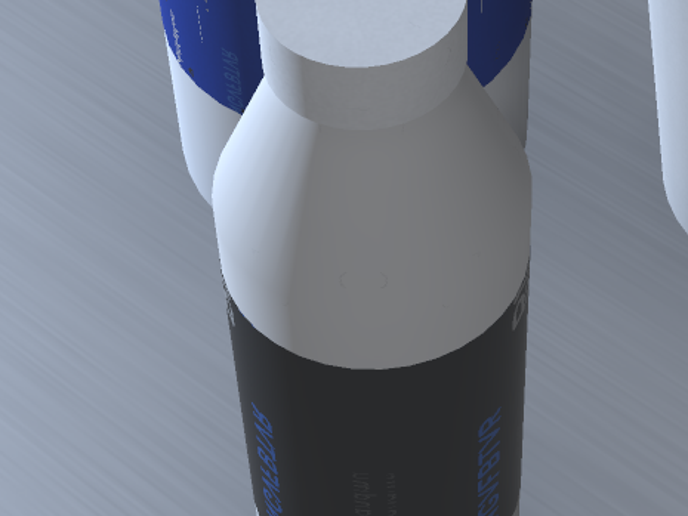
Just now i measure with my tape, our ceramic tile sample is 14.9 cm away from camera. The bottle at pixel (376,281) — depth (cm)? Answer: 32.7
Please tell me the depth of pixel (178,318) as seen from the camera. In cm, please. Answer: 45.5
